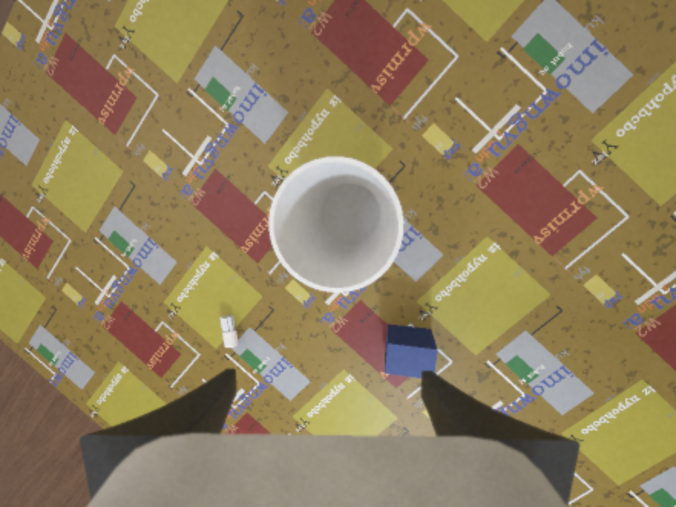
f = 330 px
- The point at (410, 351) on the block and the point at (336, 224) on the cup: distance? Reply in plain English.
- Going straight from the point at (410, 351) on the block to the point at (336, 224) on the cup covers 130 mm.
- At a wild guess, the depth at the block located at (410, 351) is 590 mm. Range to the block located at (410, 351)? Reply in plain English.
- The camera sees the block located at (410, 351) at a depth of 286 mm.
